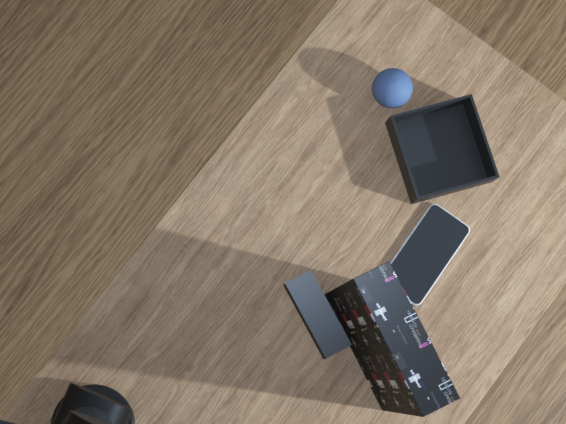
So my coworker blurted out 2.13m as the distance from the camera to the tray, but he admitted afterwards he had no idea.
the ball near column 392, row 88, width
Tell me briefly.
In reality, the ball near column 392, row 88 is 0.06m wide.
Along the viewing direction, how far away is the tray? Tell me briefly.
Seen from the camera, the tray lies at a depth of 1.75m.
